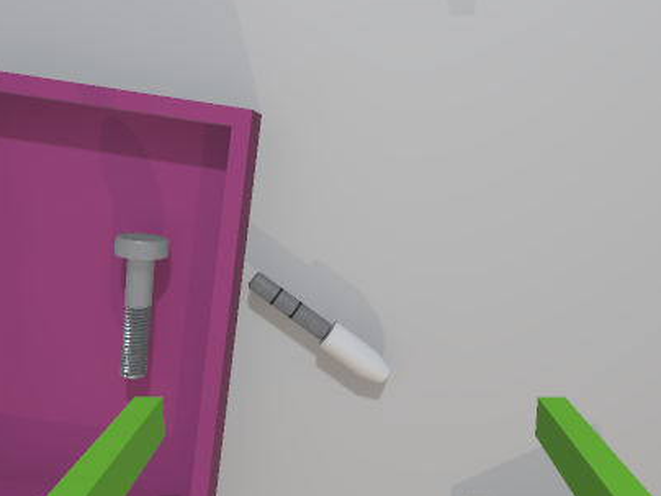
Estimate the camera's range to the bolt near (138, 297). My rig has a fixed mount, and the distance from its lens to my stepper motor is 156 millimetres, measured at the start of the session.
Around 159 millimetres
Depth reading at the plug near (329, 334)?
Around 163 millimetres
